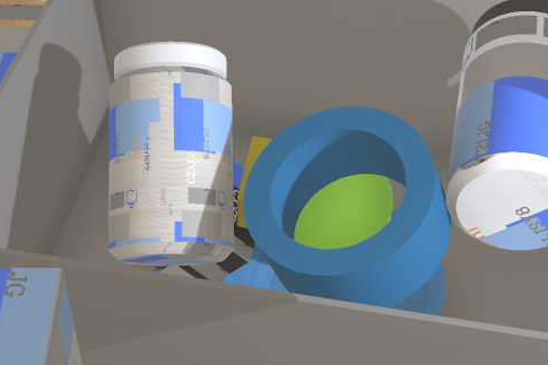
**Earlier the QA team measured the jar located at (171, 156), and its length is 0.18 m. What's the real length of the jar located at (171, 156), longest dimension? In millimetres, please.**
180

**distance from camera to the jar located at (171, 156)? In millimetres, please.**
894

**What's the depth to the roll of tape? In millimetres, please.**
907

